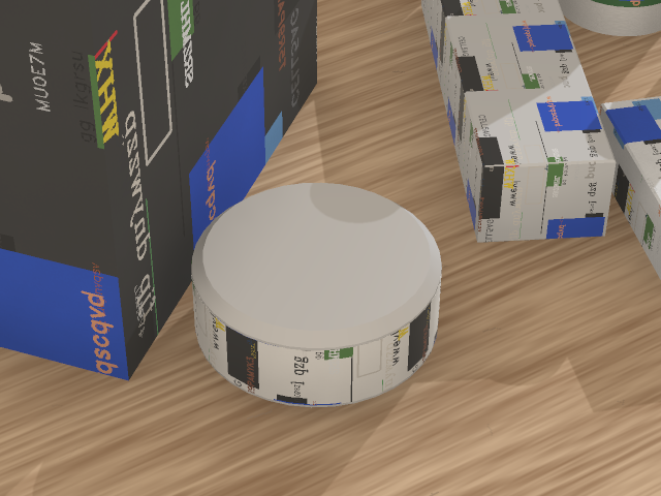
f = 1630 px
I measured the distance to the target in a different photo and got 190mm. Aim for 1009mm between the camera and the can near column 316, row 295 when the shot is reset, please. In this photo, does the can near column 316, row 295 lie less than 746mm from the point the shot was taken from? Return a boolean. True
